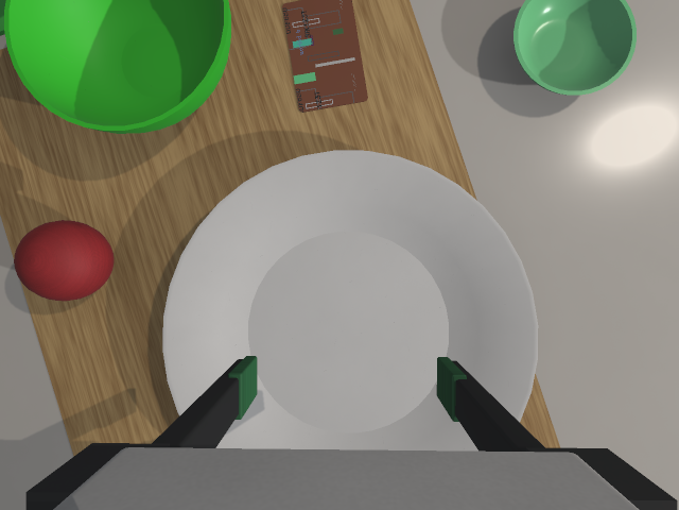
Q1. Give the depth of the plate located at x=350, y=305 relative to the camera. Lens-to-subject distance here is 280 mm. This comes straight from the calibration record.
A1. 280 mm

